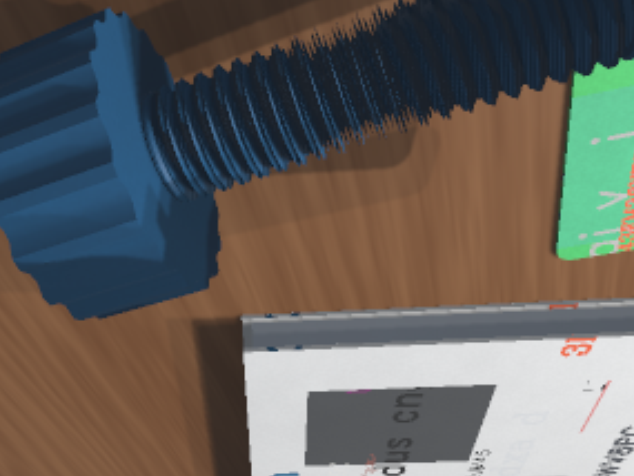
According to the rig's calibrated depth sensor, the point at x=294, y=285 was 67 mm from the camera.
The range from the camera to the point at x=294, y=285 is 67 mm.
